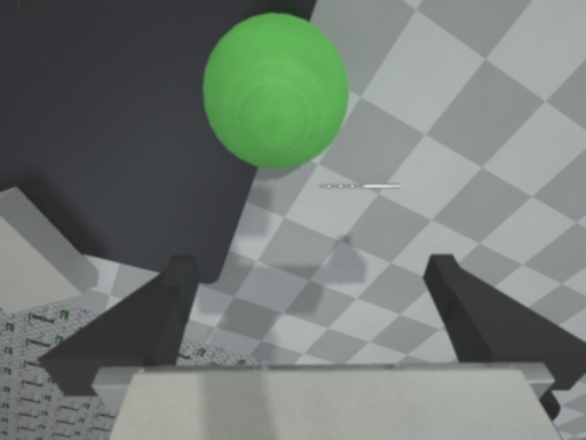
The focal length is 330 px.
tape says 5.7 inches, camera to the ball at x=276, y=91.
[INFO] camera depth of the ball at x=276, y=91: 5.7 inches
